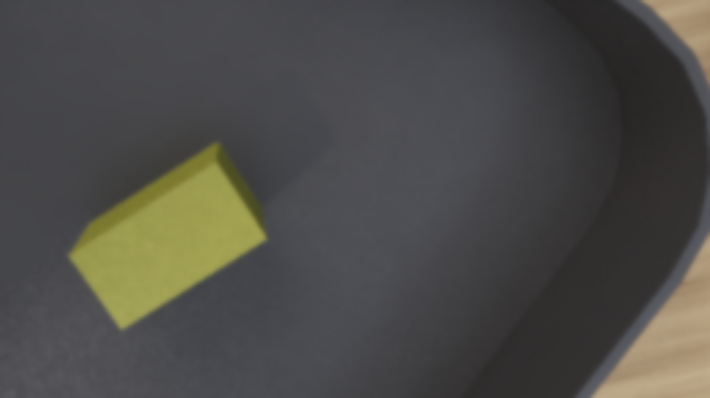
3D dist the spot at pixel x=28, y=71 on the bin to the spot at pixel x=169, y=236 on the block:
7 cm
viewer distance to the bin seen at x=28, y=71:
28 cm
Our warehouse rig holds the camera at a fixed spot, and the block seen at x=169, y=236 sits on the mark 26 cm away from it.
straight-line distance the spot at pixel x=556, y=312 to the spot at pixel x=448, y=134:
7 cm
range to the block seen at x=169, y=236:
26 cm
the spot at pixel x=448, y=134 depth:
30 cm
